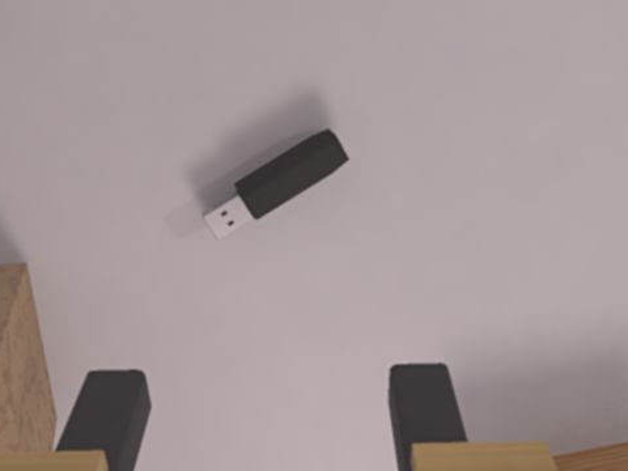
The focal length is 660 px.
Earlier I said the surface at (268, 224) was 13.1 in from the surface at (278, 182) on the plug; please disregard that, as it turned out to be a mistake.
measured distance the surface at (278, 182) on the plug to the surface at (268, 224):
0.8 in
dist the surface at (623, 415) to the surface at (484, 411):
2.6 in
